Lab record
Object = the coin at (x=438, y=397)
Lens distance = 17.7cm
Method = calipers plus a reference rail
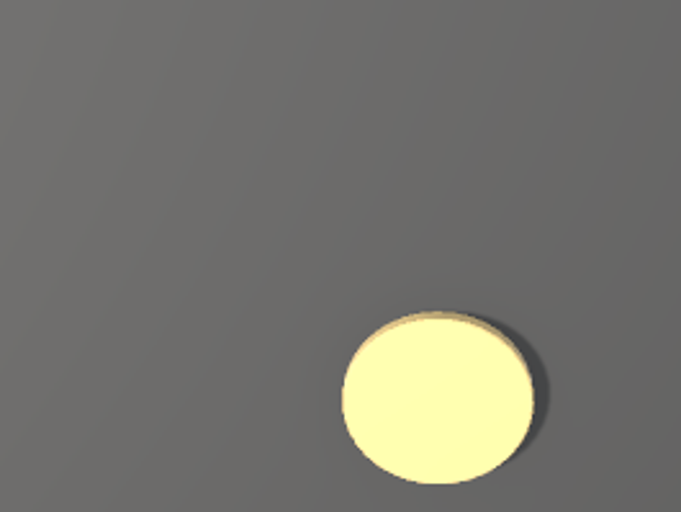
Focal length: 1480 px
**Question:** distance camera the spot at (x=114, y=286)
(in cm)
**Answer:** Roughly 17.6cm

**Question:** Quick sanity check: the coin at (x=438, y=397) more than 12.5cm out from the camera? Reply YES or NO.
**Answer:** YES

